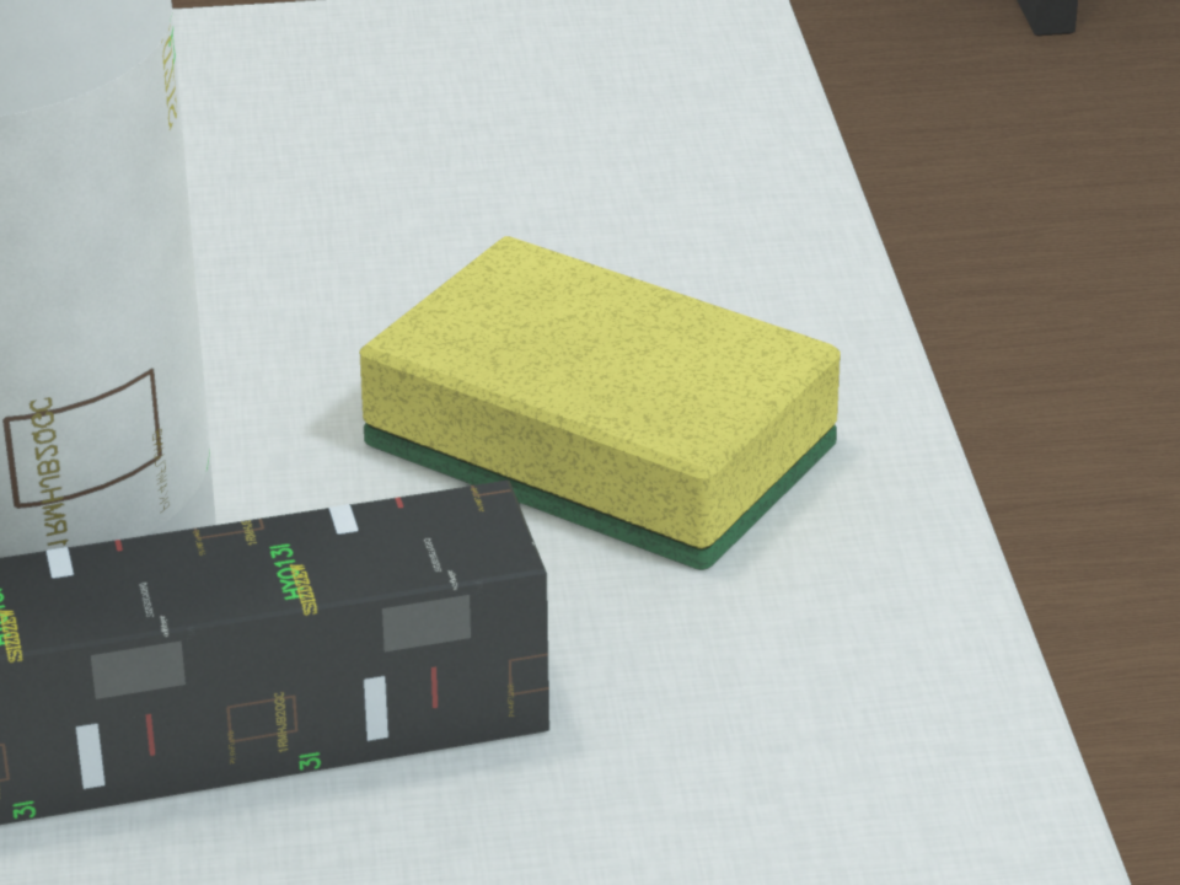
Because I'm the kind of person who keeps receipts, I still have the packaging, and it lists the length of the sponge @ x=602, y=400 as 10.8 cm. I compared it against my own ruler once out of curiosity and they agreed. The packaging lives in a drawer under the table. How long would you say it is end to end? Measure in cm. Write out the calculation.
True size: about 10.8 cm (as stated)
No estimate is needed, so the answer is 10.8 cm.
